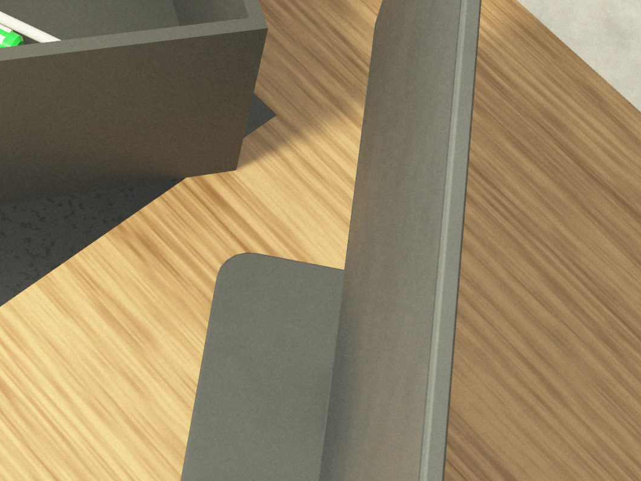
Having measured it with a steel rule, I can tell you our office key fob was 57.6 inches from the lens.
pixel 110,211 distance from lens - 45.1 inches
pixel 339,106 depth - 48.5 inches
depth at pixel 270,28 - 49.6 inches
